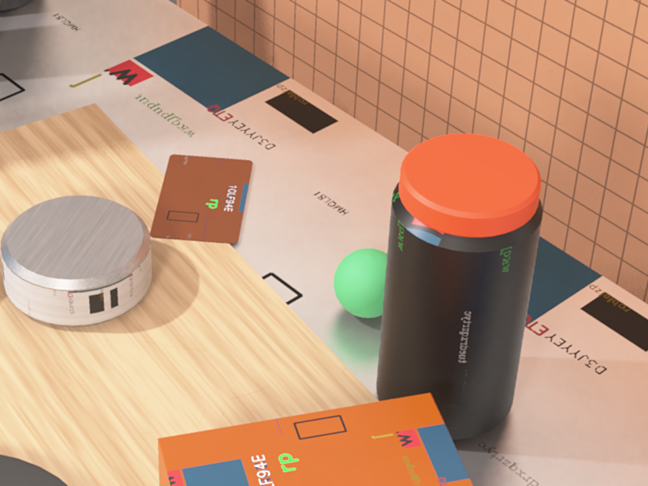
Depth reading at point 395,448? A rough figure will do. Around 0.76 m
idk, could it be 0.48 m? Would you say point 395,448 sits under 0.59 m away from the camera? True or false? False
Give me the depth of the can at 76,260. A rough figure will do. Around 0.91 m
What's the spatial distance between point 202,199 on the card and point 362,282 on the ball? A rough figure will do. Around 0.15 m
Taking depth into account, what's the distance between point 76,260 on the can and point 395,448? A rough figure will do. Around 0.24 m
